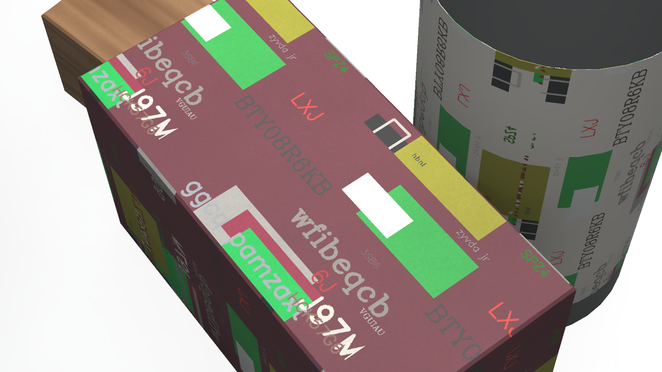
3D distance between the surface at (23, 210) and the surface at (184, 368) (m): 0.081
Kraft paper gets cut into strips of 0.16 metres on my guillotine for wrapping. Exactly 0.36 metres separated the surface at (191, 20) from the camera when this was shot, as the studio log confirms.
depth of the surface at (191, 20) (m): 0.36
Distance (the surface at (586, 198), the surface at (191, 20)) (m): 0.121
